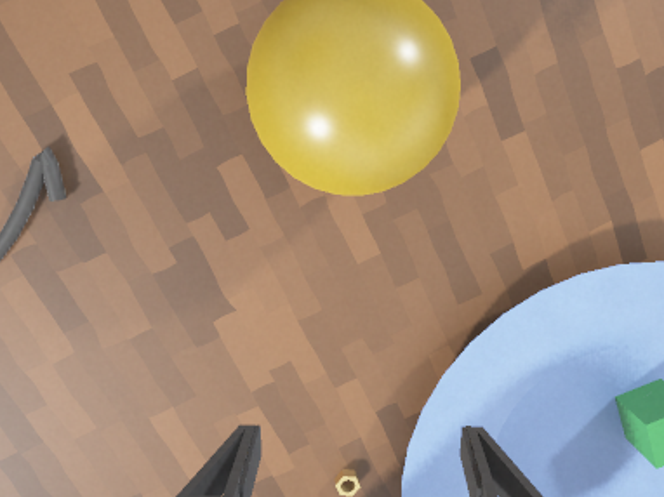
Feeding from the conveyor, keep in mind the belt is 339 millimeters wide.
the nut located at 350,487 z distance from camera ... 250 millimeters.
